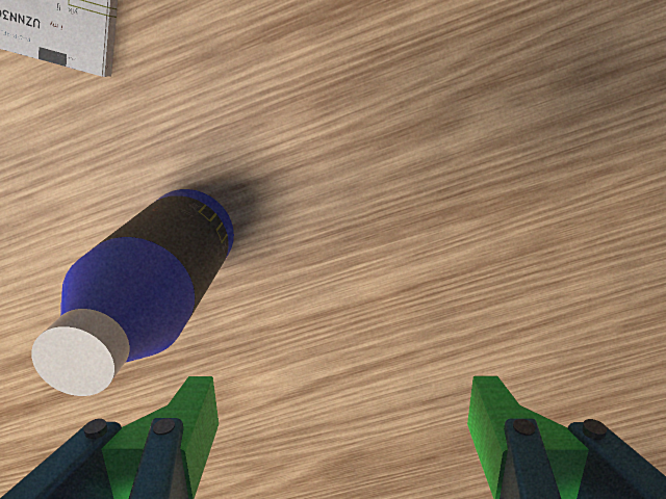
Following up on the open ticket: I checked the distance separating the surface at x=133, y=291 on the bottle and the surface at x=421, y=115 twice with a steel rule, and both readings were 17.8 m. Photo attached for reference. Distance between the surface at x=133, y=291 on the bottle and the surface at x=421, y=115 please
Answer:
I think there's been a mix-up: it looks like 17.8 cm, not 17.8 m.
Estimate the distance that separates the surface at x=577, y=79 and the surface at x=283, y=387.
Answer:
26.8 cm.
